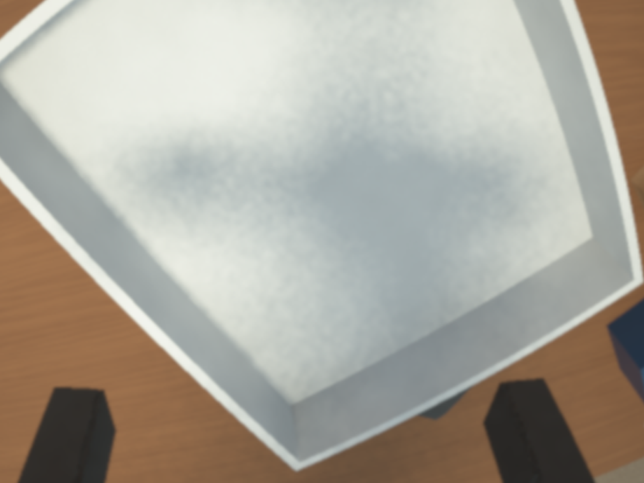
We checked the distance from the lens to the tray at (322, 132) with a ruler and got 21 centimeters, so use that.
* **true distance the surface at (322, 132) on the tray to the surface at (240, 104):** 3.3 centimeters
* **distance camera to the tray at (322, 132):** 21 centimeters
